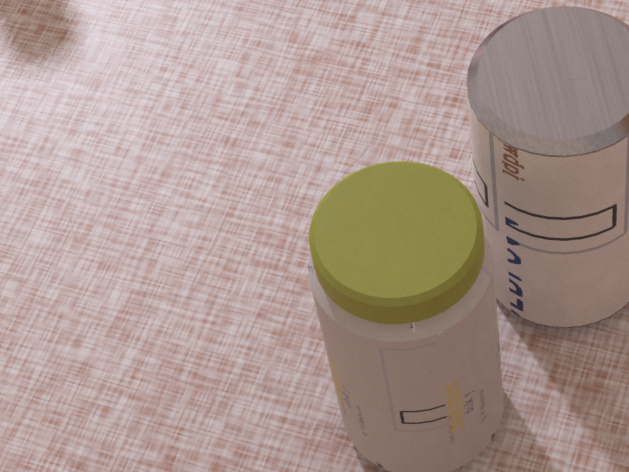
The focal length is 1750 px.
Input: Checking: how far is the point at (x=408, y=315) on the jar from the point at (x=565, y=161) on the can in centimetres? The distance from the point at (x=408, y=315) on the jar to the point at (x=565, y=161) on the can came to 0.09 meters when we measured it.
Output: 9
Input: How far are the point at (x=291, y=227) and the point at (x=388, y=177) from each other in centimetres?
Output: 17.1
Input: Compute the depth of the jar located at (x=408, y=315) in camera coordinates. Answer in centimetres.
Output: 63.6
